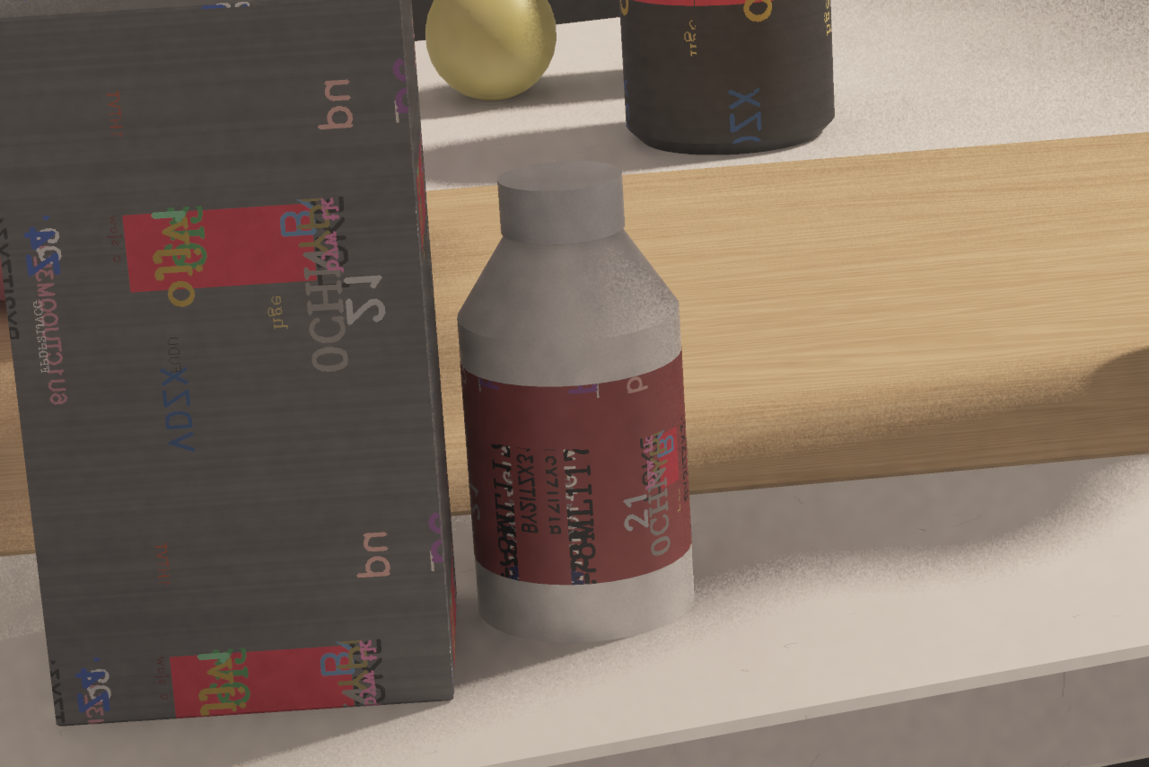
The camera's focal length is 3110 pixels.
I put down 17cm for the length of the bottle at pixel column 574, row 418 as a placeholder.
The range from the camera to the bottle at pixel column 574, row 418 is 73.4cm.
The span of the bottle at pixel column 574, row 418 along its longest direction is 11.6cm.
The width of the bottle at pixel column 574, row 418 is 5.3cm.
